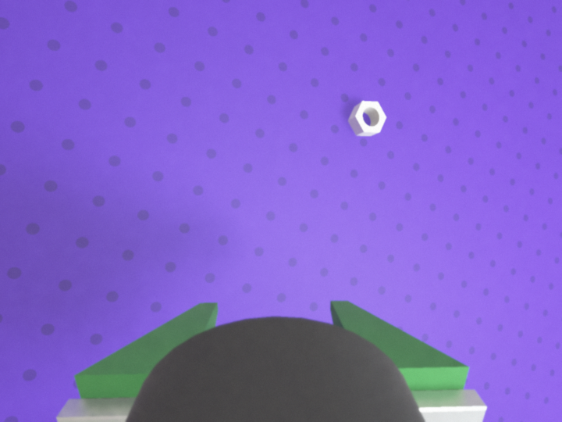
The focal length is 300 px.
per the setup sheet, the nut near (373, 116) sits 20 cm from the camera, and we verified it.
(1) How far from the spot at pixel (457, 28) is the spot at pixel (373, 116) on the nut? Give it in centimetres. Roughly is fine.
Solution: 11 cm
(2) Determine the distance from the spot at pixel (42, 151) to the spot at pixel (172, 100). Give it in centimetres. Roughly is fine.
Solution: 7 cm
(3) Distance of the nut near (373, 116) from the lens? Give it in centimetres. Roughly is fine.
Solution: 20 cm
